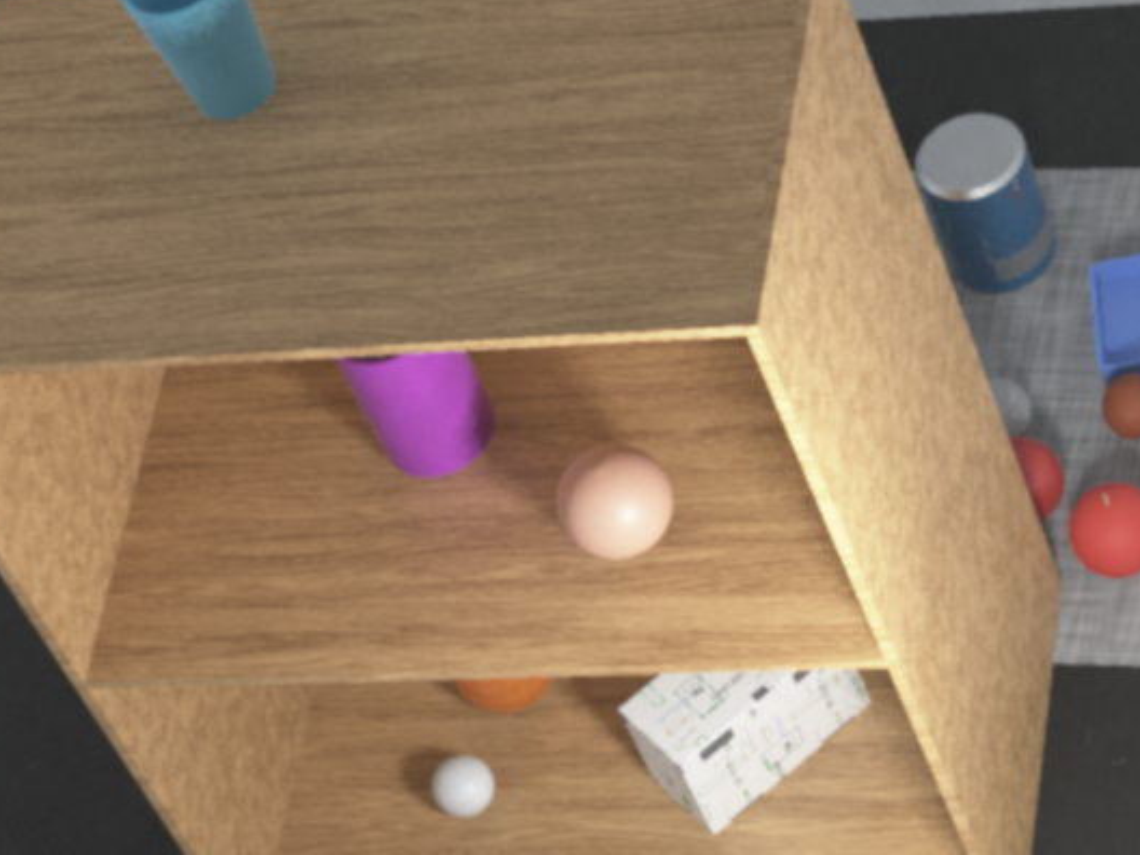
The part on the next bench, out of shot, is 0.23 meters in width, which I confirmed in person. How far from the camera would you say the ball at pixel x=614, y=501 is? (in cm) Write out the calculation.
Real span ≈ 6.6 cm
Edges: (574, 541), (655, 461)
Apparent span = √((655 − 574)² + (541 − 461)²) = 114 px
Focal length ≈ 4710 px
Depth = focal length × real span ÷ apparent span = 4710 × 6.6 ÷ 114 = 272.7 cm
